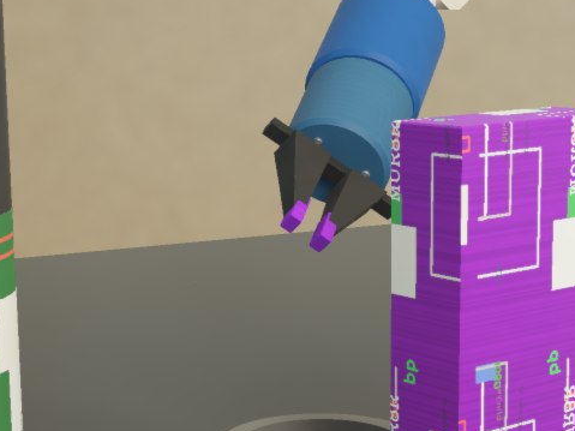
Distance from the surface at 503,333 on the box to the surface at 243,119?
Approx. 391.1cm.
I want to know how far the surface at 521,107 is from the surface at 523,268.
Approx. 369.5cm.
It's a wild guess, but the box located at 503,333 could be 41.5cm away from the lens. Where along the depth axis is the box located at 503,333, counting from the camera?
Approx. 59.9cm.
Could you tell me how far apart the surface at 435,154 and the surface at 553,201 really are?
Approx. 5.8cm.
